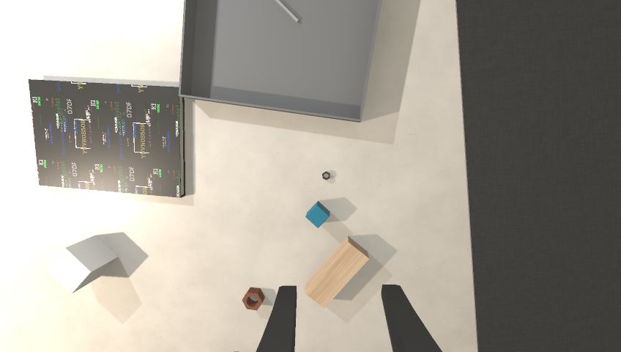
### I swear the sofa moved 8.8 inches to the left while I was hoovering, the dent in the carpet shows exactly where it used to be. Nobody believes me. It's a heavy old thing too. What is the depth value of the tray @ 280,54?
Approximately 13.3 inches.

